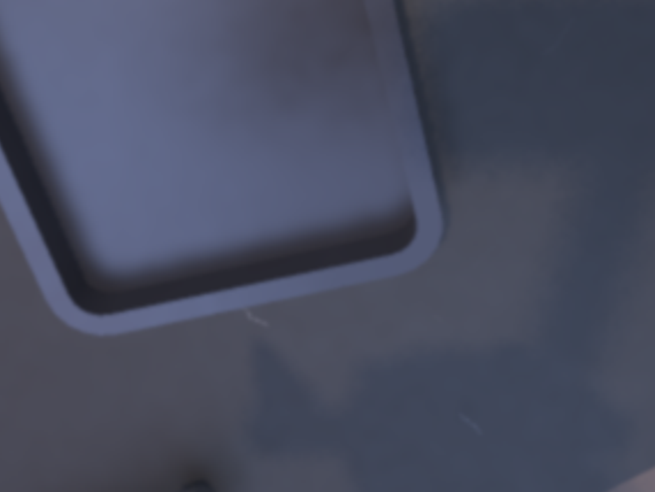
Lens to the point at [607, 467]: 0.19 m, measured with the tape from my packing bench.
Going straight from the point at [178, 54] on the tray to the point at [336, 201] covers 0.037 m.
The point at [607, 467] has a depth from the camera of 0.19 m.
